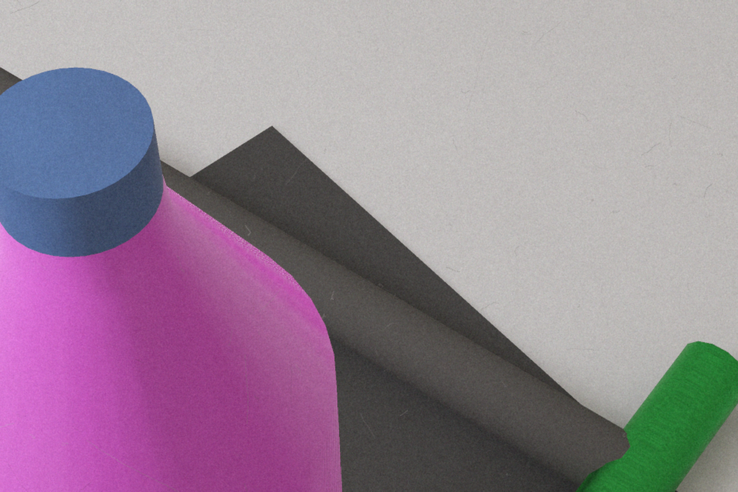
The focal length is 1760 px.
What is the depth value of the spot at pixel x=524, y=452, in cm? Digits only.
61
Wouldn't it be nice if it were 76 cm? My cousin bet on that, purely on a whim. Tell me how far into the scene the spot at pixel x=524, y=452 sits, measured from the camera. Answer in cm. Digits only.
61
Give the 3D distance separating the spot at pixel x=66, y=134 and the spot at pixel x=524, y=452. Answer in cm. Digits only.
33.9
